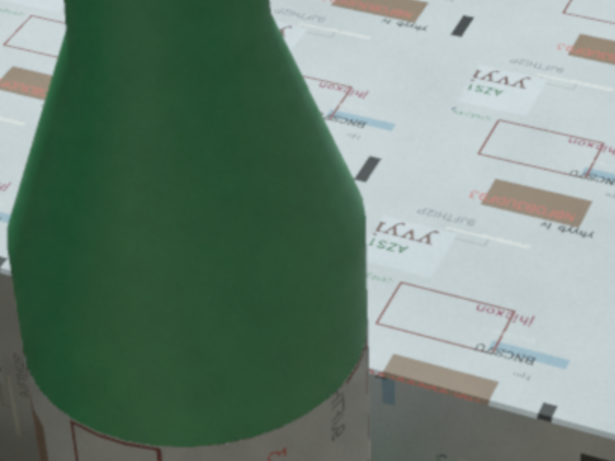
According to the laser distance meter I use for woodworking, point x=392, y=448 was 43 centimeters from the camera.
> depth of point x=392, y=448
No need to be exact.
43 centimeters
